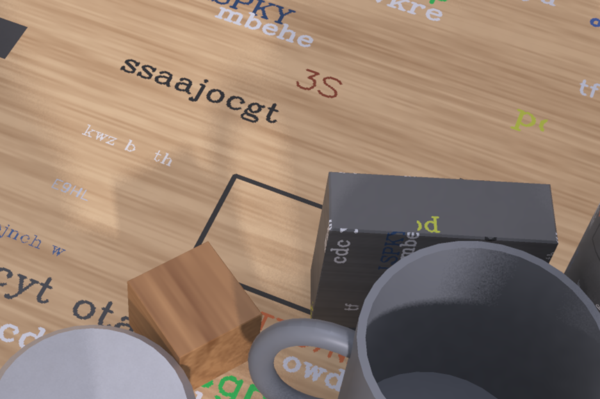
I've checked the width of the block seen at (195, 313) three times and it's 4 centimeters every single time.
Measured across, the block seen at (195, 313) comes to 4 centimeters.
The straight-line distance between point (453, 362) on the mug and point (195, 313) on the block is 10.5 centimeters.
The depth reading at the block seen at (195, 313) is 47.5 centimeters.
